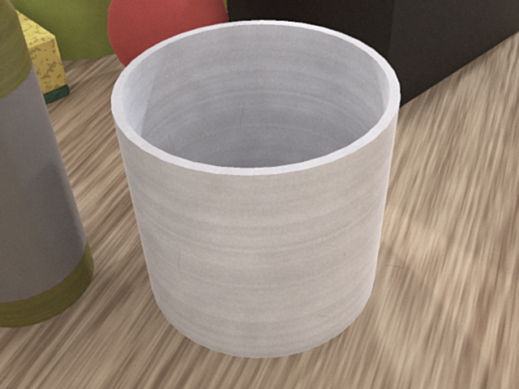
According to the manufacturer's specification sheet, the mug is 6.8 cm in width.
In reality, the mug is 6.8 cm wide.
